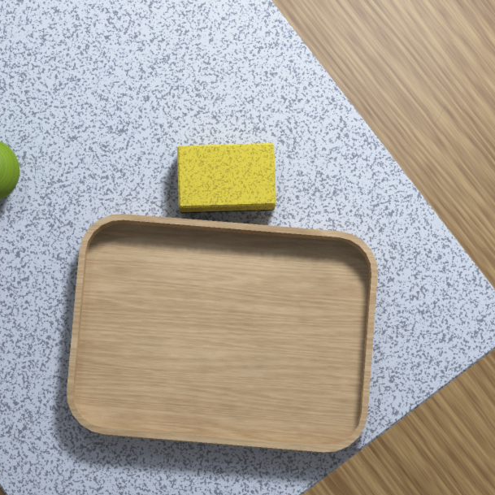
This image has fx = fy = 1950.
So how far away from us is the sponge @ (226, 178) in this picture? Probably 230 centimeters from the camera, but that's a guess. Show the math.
True size ≈ 9.8 cm
Edges: (178, 179), (275, 176)
Size in pixels = sqrt((275 - 178)^2 + (179 - 176)^2) = 97 px
Distance from the camera = focal length * true size / size in pixels = 1950 * 9.8 / 97 = 197.0 cm
